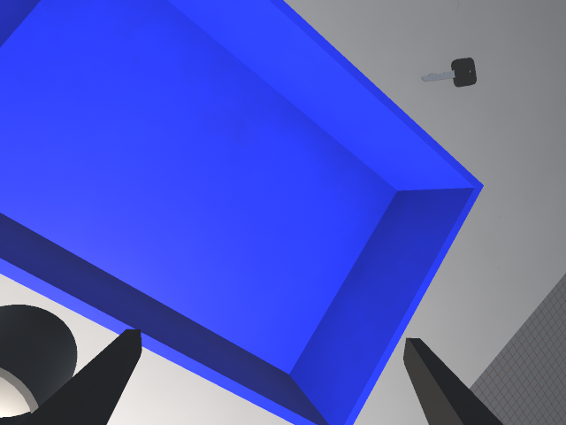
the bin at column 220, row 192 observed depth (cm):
25.1
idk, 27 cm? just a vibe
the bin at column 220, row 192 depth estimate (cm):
25.1
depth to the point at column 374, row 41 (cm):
28.9
